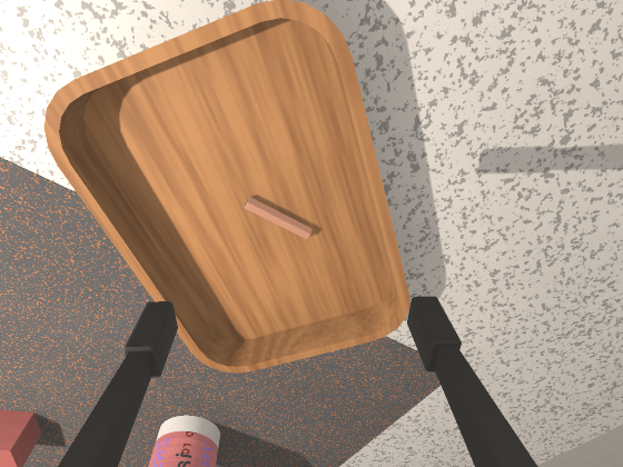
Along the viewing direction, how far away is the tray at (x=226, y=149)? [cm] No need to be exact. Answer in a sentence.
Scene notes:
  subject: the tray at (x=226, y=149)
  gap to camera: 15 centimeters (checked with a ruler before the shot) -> Seen from the camera, the tray at (x=226, y=149) lies at a depth of 15 centimeters.
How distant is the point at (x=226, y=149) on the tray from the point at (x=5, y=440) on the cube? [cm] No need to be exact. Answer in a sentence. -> A string stretched from the point at (x=5, y=440) on the cube to the point at (x=226, y=149) on the tray would measure 23 centimeters.
